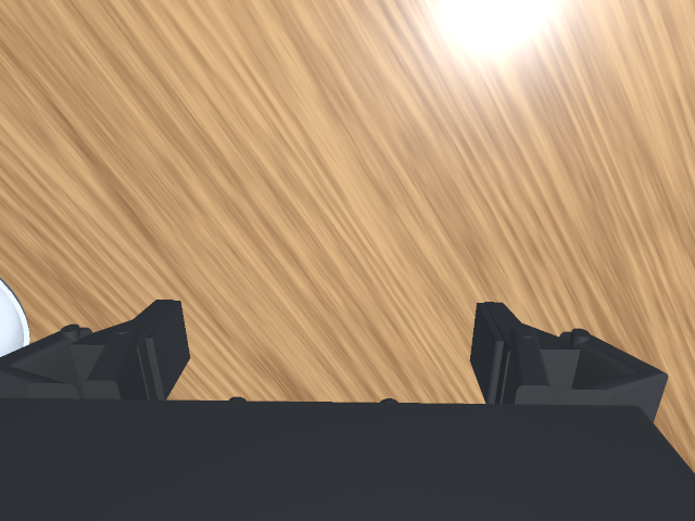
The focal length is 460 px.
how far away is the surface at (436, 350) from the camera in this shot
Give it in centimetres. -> 25.5
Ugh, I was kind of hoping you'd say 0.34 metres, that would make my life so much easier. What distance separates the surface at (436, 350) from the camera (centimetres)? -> 25.5
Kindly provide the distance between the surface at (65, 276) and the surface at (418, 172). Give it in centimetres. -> 19.5
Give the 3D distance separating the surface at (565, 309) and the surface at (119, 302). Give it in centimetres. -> 24
